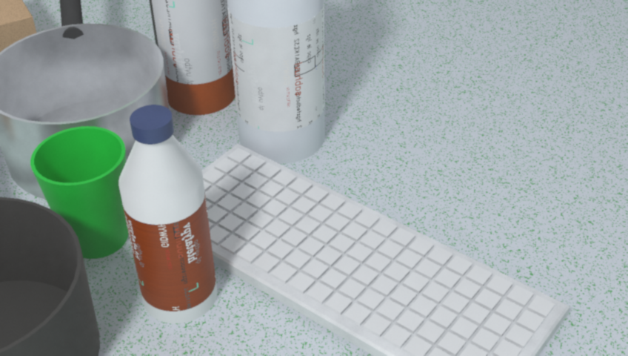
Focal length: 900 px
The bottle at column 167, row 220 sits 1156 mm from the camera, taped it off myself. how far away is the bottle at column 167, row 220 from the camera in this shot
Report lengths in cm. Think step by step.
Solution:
Depth ~ 115.6 cm (as stated)
No estimate is needed, so the answer is 115.6 cm.
